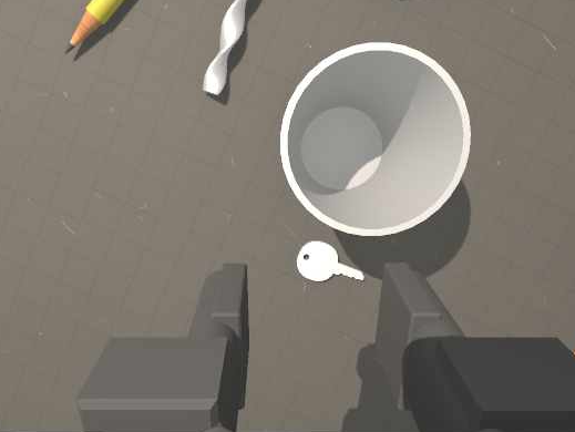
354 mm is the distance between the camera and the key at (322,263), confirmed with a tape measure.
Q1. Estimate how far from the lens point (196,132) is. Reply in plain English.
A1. That's 339 mm.

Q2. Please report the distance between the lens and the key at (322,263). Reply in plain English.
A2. That's given as 354 mm.

